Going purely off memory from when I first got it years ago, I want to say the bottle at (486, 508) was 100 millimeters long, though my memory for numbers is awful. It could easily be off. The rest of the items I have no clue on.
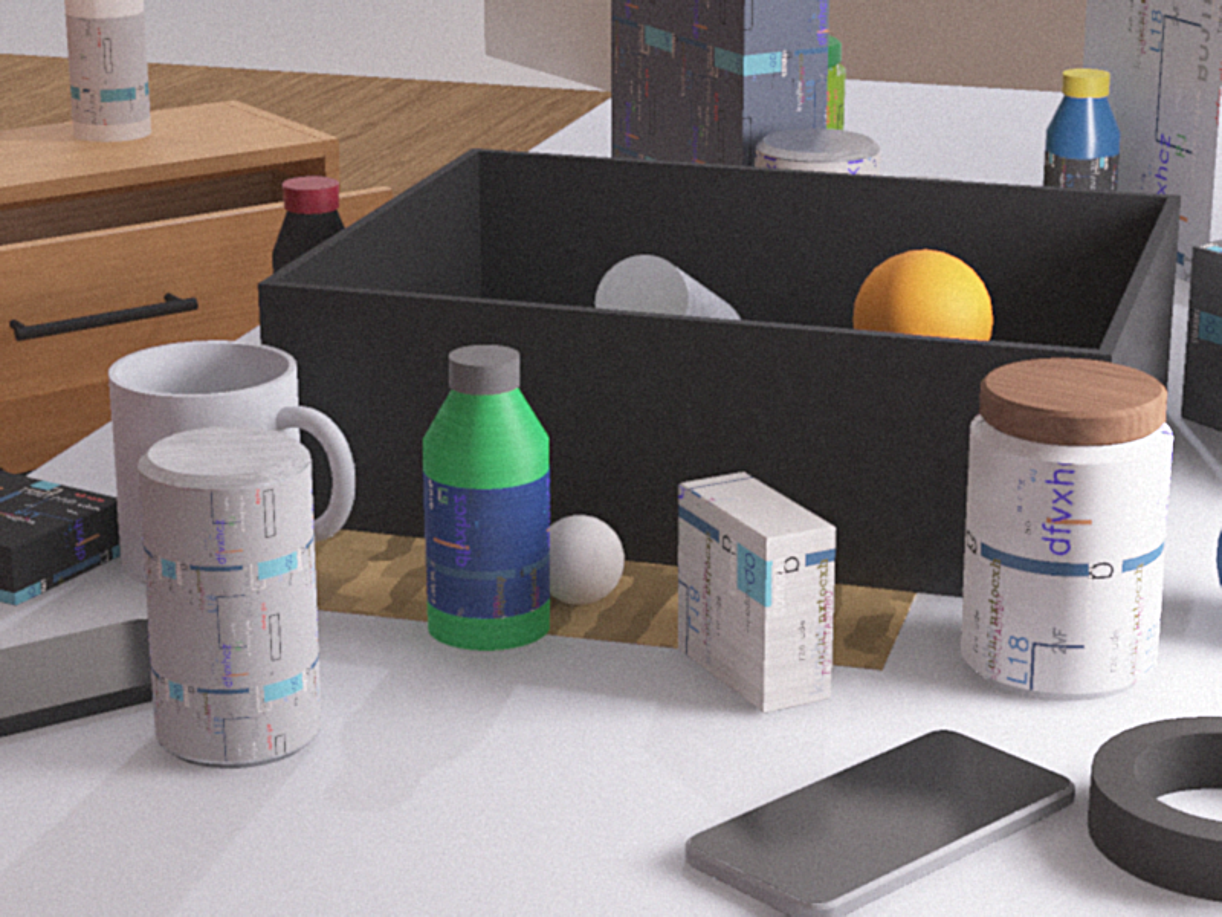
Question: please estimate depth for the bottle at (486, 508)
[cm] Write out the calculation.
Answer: Actual size: about 13.1 cm
Opposite edges: (486, 346), (486, 650)
Size in the image = 650 - 346 = 304 px
Focal length: about 2690 px
Distance from the camera = focal length * actual size / size in the image = 2690 * 13.1 / 304 = 115.9 cm
